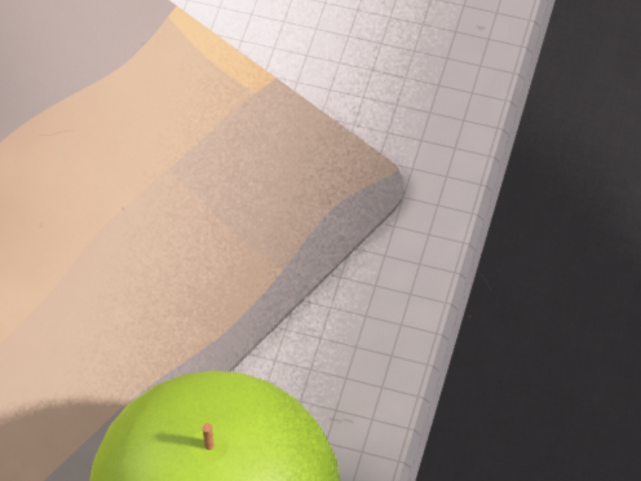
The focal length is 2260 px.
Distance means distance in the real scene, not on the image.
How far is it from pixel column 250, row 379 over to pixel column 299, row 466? about 1.2 inches
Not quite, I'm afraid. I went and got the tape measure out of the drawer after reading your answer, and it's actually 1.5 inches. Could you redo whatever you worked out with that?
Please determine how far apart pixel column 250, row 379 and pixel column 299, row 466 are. 1.5 inches
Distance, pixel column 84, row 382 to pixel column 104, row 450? about 3.2 inches
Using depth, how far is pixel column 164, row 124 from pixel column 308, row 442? about 7.4 inches
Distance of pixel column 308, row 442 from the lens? about 29.2 inches
